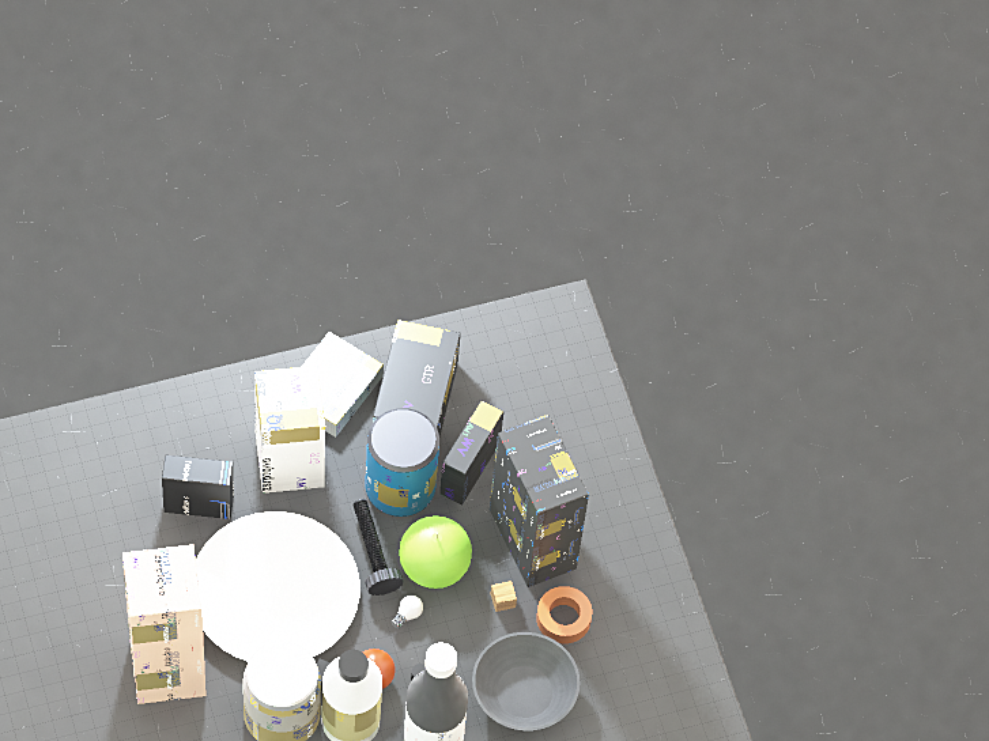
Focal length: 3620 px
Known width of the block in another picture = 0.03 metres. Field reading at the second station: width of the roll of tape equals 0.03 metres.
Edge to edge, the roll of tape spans 0.03 metres.
